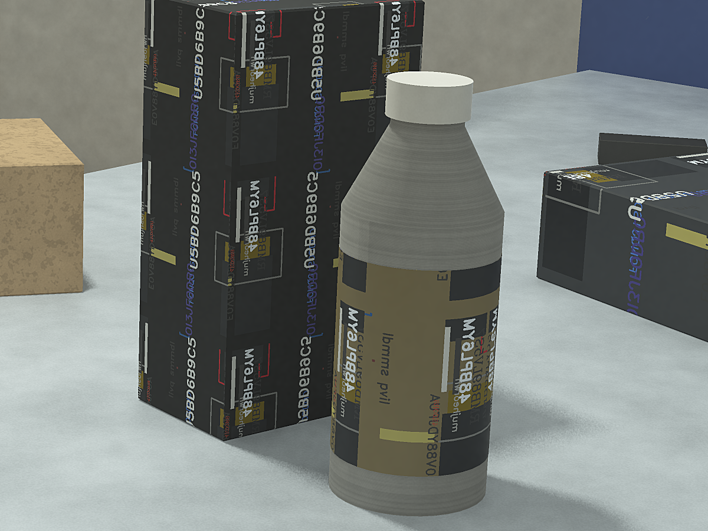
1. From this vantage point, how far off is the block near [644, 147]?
It's 50.5 inches away.
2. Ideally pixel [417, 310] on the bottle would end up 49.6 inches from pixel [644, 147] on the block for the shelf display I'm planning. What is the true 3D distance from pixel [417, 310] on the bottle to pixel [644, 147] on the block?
Around 24.8 inches, point to point.
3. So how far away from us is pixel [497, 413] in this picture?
31.9 inches.
